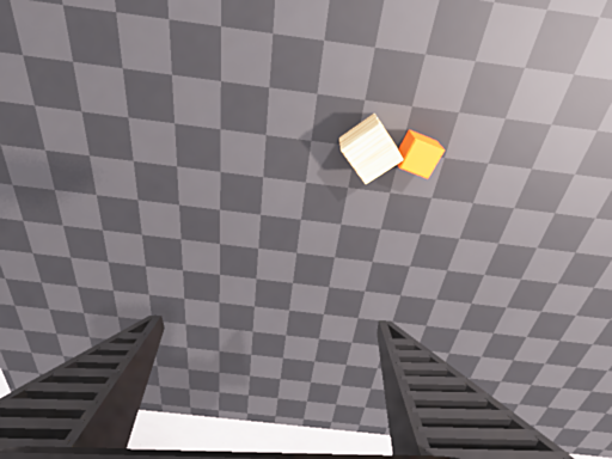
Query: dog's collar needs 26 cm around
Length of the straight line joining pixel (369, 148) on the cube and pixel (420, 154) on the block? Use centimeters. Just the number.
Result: 2.8
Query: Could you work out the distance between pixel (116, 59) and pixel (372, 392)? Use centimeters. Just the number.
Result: 30.5
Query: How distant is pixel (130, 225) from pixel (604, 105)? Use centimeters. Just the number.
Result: 28.4
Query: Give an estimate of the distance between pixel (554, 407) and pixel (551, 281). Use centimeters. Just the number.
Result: 14.3
